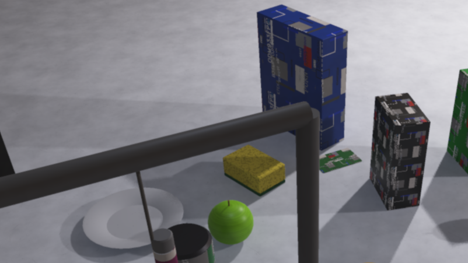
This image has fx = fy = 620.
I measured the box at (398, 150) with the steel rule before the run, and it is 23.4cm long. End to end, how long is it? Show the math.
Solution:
True size ≈ 23.4 cm (from the question)
So the length is 23.4 cm.
